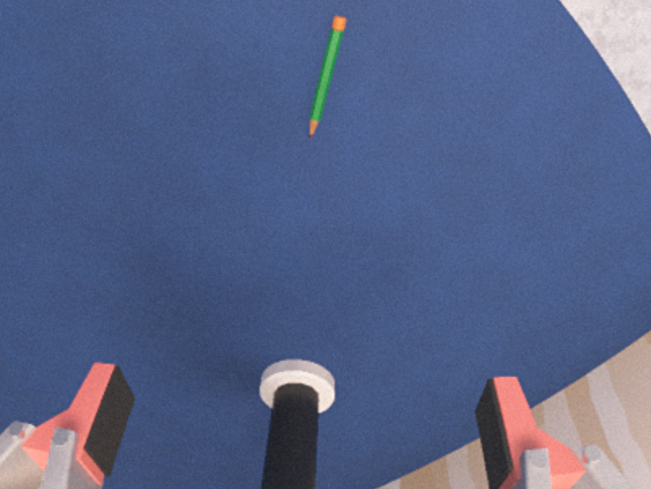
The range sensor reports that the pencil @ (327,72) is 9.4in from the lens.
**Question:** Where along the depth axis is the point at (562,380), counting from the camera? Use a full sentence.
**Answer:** Measured from the camera, the point at (562,380) is 15.3in away.

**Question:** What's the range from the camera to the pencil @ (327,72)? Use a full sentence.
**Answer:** The pencil @ (327,72) is at a depth of 9.4in.

